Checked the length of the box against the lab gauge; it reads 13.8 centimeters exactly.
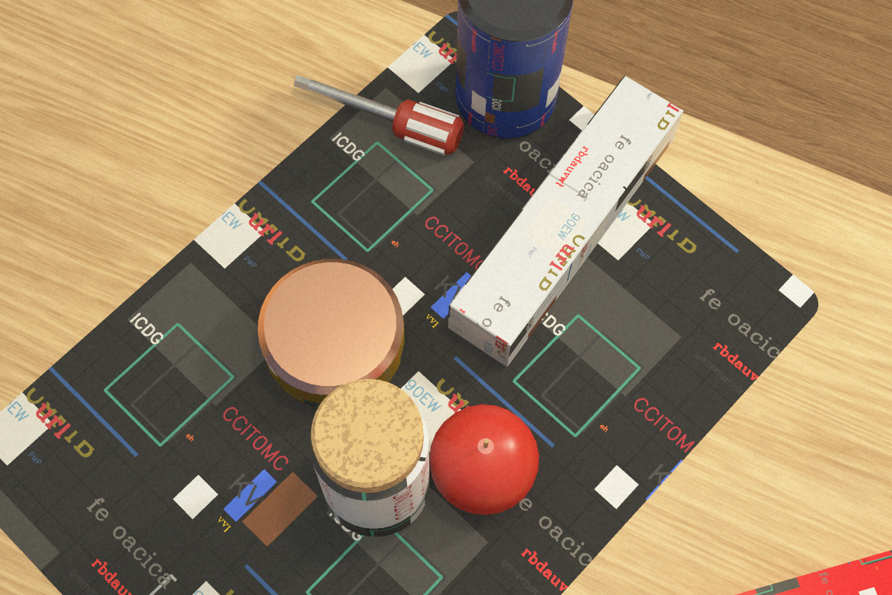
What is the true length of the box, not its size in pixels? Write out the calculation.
True size: about 13.8 cm, as given
There's nothing to calculate: the length is 13.8 cm.
